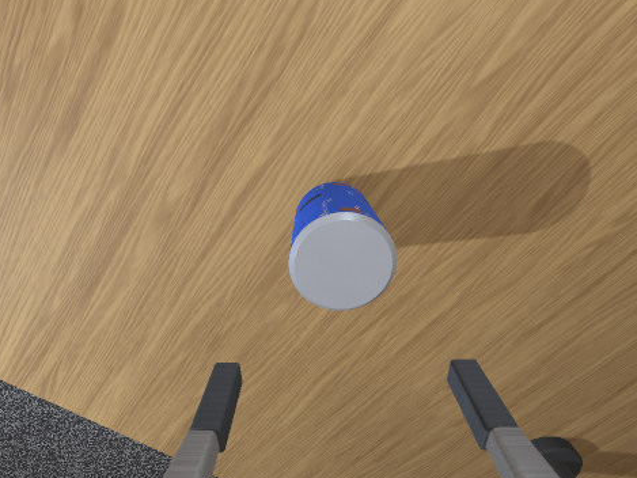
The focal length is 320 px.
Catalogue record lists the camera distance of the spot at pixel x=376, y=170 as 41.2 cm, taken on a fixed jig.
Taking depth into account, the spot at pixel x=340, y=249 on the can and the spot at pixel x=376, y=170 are 16.5 cm apart.
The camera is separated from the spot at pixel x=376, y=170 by 41.2 cm.
